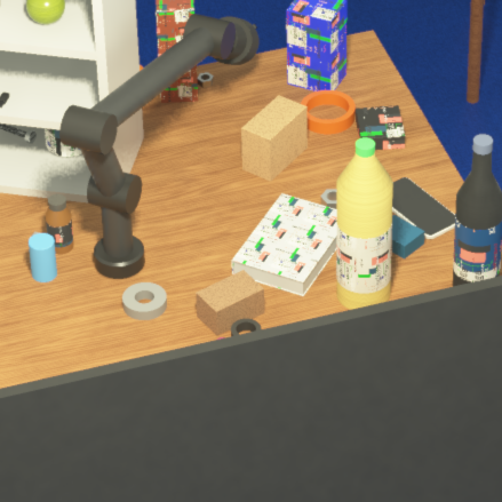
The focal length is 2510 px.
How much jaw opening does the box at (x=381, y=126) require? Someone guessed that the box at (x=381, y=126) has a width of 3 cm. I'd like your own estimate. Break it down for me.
Distance ≈ 437.1 cm
Edge pixels: (357, 129), (403, 126)
Apparent size = √((403 − 357)² + (129 − 126)²) = 46 px
True size = distance × apparent size ÷ focal length = 437.1 × 46 ÷ 2510 = 8.0 cm
